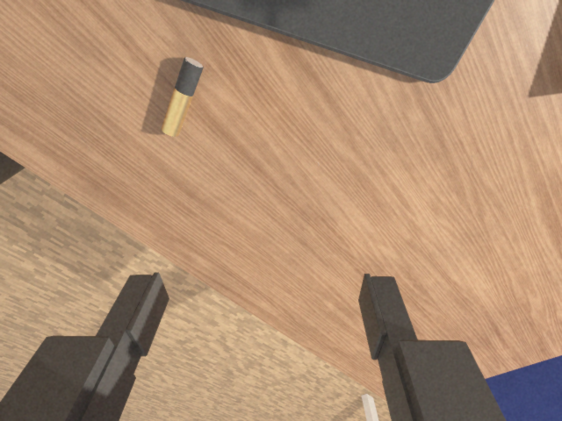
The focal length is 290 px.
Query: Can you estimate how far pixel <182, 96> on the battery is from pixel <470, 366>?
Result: As the crow flies, pixel <182, 96> on the battery to pixel <470, 366> is 169 mm.
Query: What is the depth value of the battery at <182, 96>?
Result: The distance between the lens and the battery at <182, 96> is 160 mm.
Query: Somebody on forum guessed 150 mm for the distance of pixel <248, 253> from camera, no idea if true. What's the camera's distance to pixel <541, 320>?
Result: The distance from the camera to pixel <541, 320> is 310 mm.
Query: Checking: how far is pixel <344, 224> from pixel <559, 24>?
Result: The direct distance between pixel <344, 224> and pixel <559, 24> works out to 164 mm.
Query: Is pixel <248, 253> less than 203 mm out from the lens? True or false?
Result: False
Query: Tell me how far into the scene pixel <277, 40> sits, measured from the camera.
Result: The z-distance from the camera to pixel <277, 40> is 154 mm.
